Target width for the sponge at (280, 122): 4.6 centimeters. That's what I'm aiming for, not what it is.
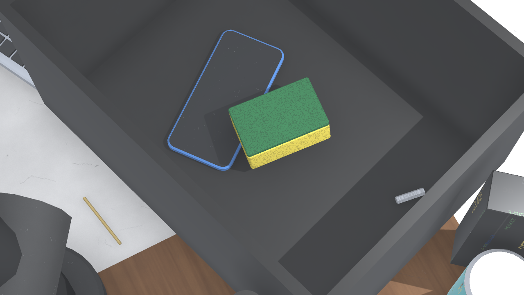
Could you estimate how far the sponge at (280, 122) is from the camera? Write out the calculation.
Real span ≈ 9.1 cm
Endpoints: (239, 139), (321, 106)
Apparent span = √((321 - 239)² + (139 - 106)²) = 88 px
Focal length ≈ 1000 px
Depth = focal length · real span / apparent span = 1000 · 9.1 / 88 = 103.4 cm
